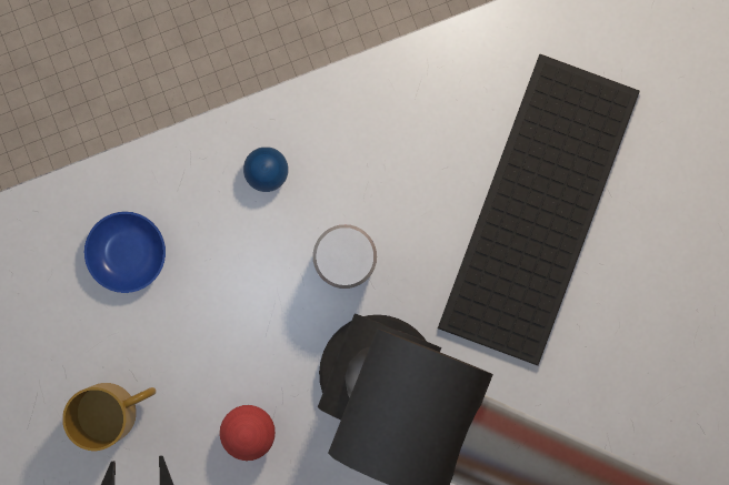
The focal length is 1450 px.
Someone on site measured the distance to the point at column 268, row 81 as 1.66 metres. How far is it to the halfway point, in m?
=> 0.83
